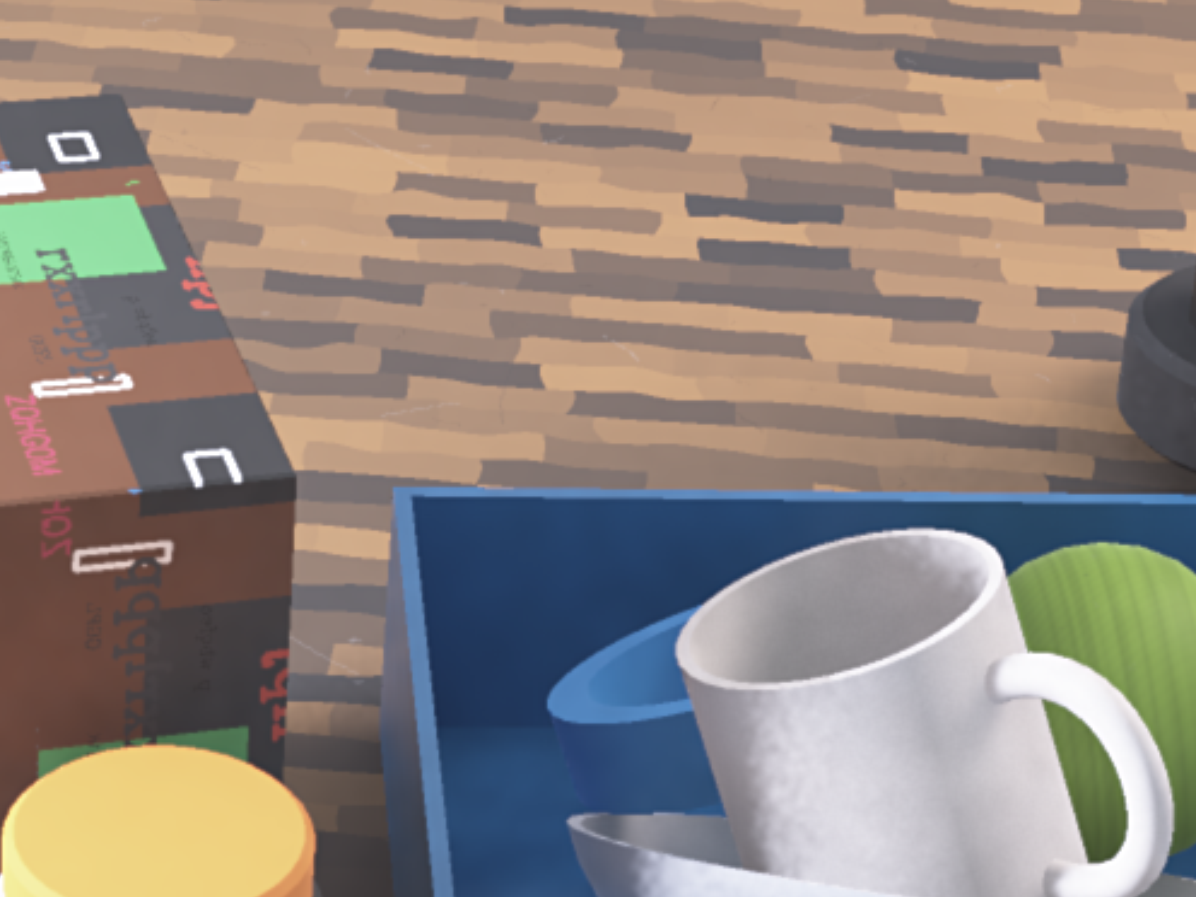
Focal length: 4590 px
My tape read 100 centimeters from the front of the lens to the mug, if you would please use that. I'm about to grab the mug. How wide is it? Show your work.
Distance = 100.0 cm, as given
Edge pixels: (685, 684), (1154, 743)
Span in pixels = sqrt((1154 - 685)^2 + (743 - 684)^2) = 473 px
Physical span = distance * span in pixels / focal length = 100.0 * 473 / 4590 = 10.3 cm
